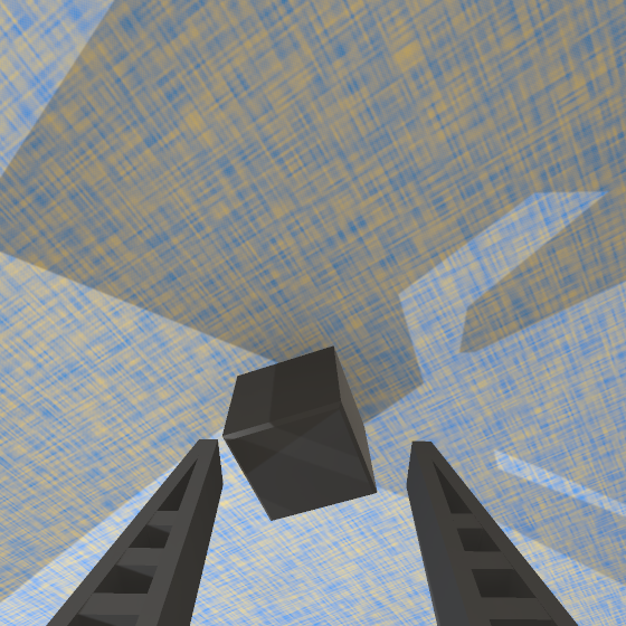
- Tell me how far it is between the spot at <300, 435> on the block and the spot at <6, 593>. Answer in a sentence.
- A straight line from the spot at <300, 435> on the block to the spot at <6, 593> would be 17.2cm long.
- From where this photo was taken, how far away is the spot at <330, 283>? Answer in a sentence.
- Seen from the camera, the spot at <330, 283> lies at a depth of 12.2cm.
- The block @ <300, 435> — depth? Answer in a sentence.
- The distance between the lens and the block @ <300, 435> is 10.8cm.
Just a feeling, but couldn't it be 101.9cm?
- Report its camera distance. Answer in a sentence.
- The camera depth at the block @ <300, 435> is 10.8cm.
